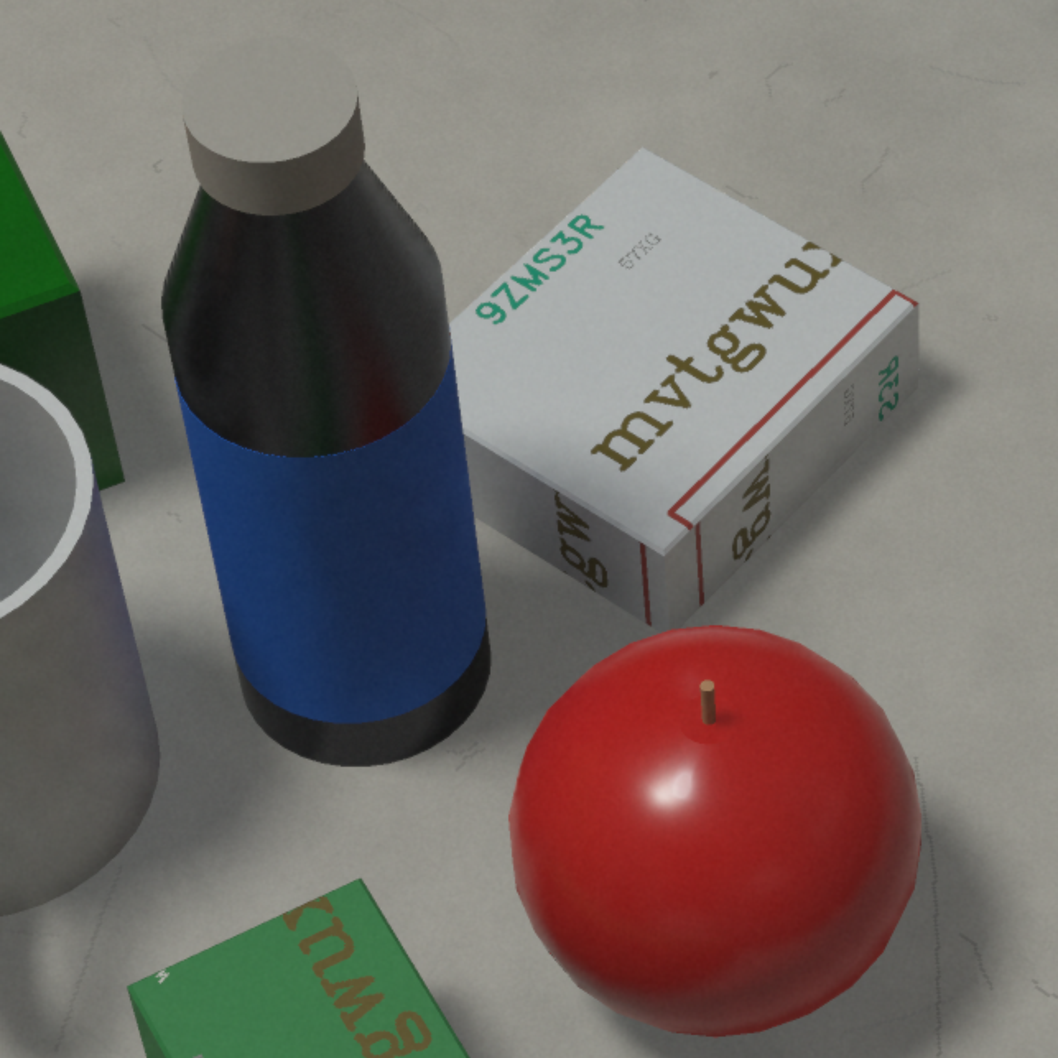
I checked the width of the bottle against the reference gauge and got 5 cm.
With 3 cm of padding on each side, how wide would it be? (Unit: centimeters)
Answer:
11
